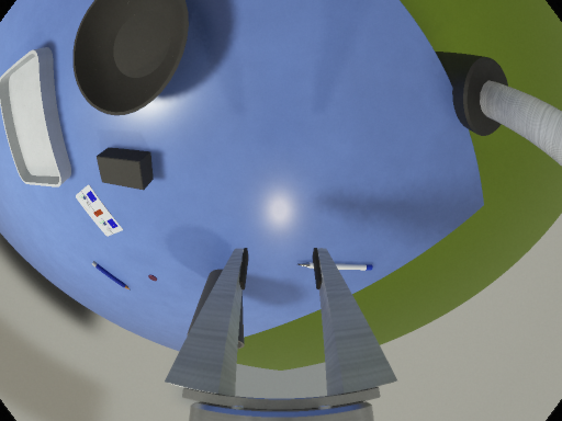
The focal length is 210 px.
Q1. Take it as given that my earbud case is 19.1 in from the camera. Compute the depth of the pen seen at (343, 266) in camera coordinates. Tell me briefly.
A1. 11.3 in.

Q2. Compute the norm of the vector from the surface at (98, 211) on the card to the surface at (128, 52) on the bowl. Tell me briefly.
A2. ~8.8 in

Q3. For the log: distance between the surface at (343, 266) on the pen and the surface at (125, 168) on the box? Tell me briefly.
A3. Roughly 11.7 in.

